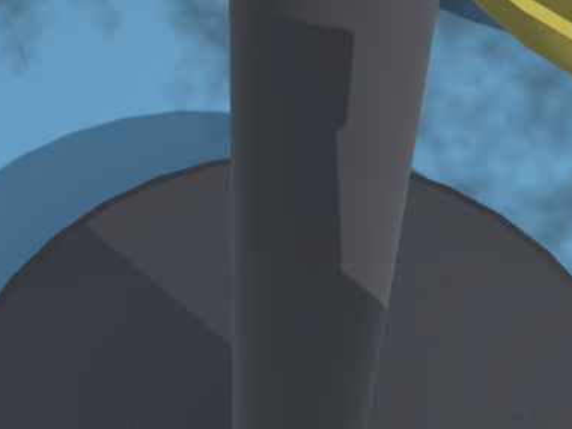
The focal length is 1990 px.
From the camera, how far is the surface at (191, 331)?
about 15.5 in
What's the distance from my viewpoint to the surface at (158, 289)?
about 15.7 in
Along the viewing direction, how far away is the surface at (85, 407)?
about 15.2 in
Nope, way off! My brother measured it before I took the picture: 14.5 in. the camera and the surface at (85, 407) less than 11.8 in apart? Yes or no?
no
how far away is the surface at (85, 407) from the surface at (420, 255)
about 2.8 in
